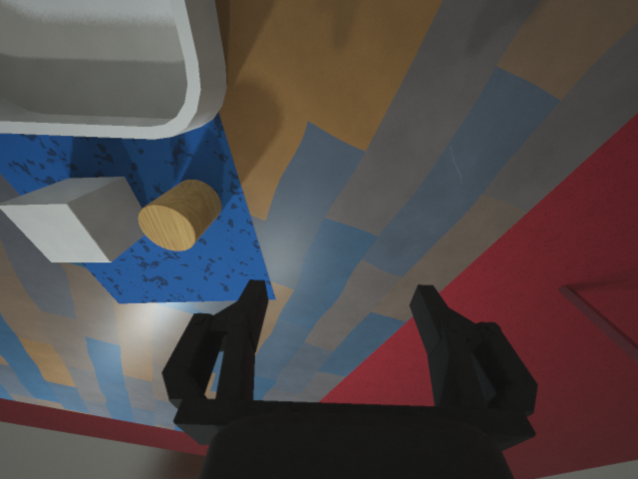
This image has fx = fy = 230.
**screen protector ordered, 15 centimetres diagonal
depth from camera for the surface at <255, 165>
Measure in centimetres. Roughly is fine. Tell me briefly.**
The z-distance from the camera to the surface at <255, 165> is 19 centimetres.

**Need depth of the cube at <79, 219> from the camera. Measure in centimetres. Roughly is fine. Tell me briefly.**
The cube at <79, 219> sits 16 centimetres from the camera.

